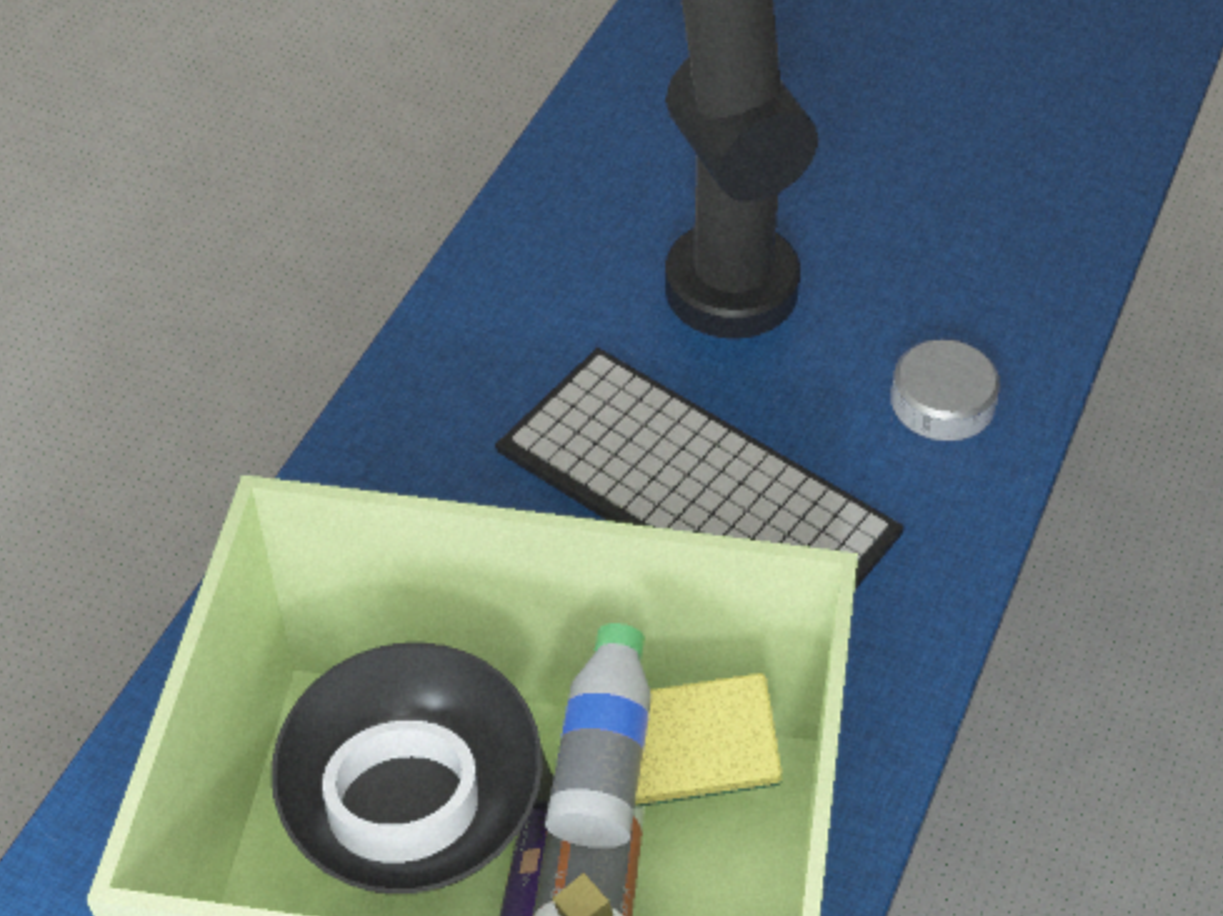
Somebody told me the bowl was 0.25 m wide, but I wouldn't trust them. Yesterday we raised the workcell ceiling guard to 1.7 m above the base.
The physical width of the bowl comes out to 0.159 m.
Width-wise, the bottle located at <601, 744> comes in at 0.048 m.
